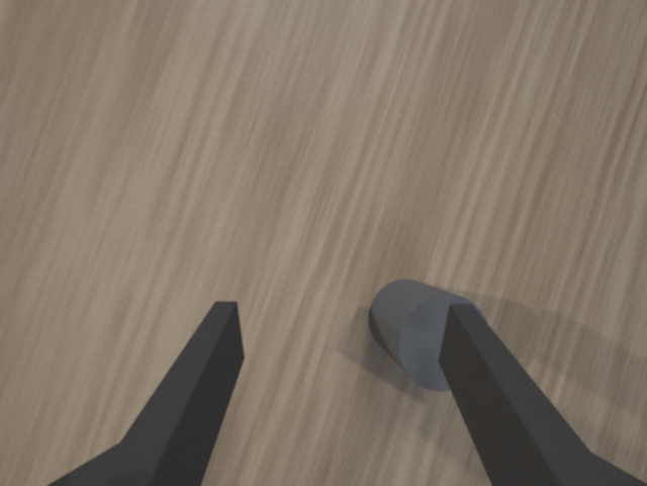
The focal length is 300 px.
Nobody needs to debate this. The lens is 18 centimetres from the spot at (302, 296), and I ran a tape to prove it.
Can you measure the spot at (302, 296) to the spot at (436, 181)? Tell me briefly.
As the crow flies, the spot at (302, 296) to the spot at (436, 181) is 10.9 centimetres.
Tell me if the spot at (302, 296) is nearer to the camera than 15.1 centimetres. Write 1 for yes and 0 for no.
0
